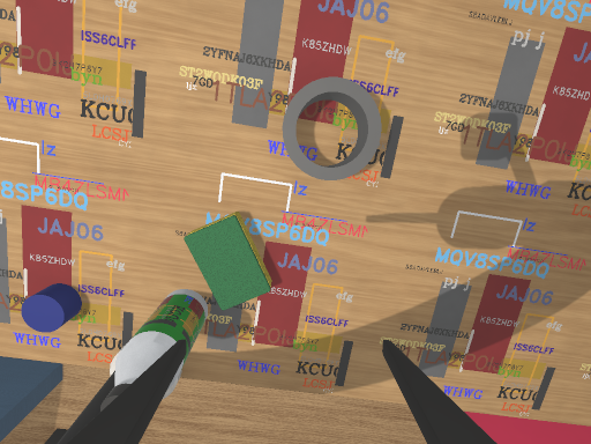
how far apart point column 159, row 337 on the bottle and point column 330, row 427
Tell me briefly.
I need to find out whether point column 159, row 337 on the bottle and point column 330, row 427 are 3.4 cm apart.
About 161 cm apart.

